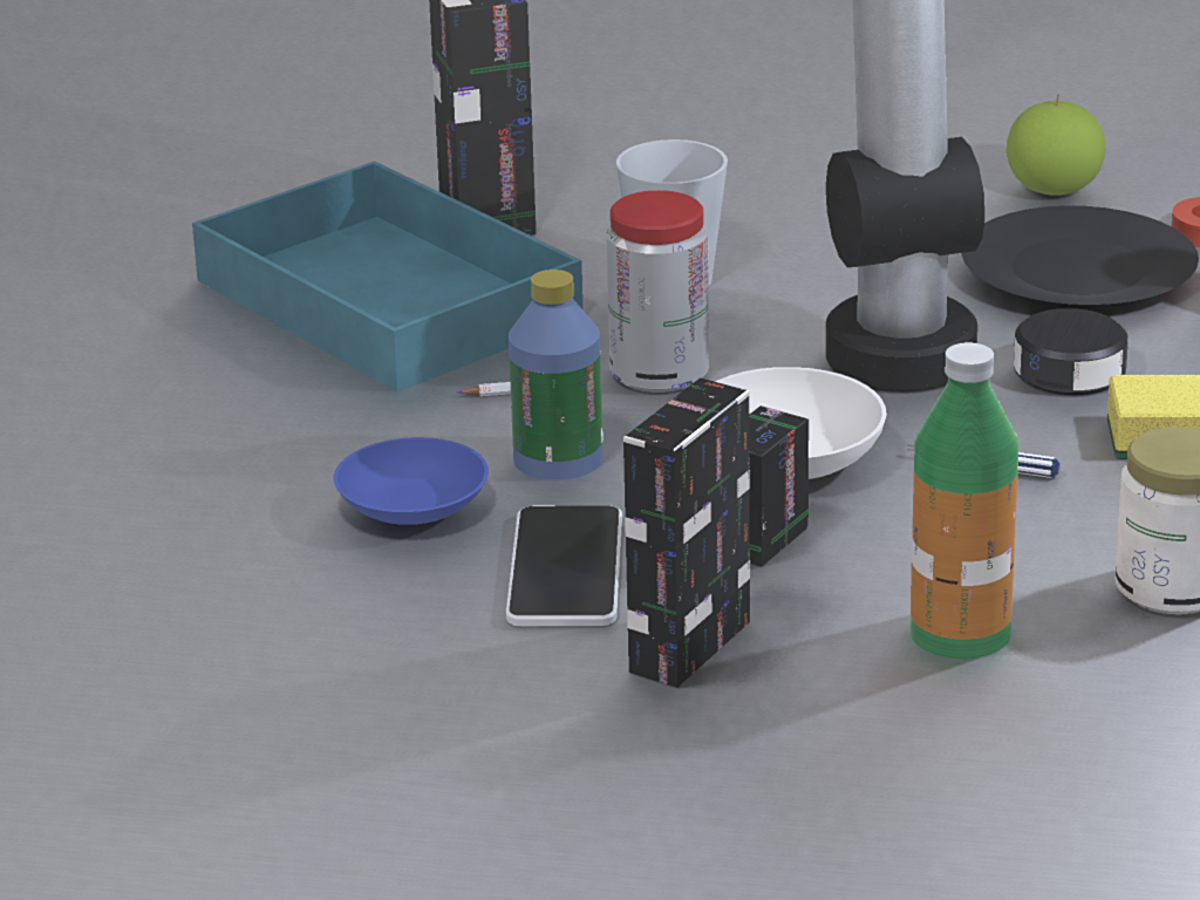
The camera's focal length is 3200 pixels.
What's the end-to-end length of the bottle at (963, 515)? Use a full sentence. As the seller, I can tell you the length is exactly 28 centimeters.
The true length of the bottle at (963, 515), not its pixel size, is 28 centimeters.
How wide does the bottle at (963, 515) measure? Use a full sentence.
The bottle at (963, 515) has a width of 9 centimeters.
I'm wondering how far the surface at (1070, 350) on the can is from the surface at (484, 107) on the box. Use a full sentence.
The distance from the surface at (484, 107) on the box to the surface at (1070, 350) on the can is 71 centimeters.
